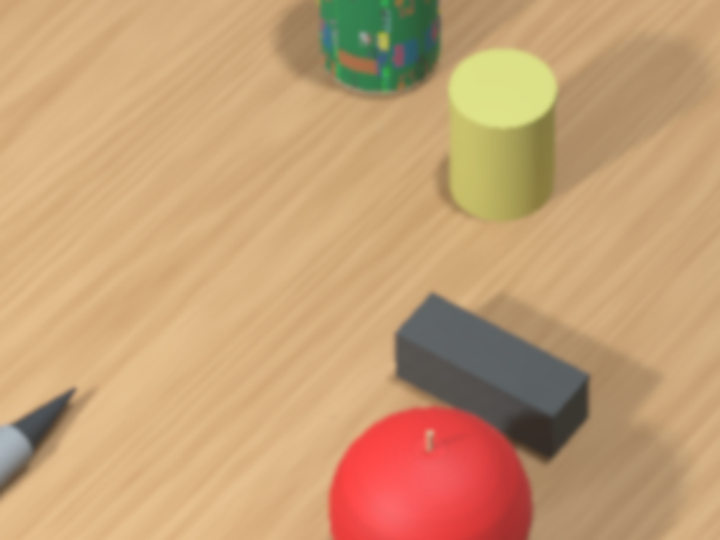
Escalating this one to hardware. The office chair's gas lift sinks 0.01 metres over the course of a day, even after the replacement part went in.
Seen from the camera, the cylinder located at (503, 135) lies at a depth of 2.17 metres.
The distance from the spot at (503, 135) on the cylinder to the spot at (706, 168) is 0.11 metres.
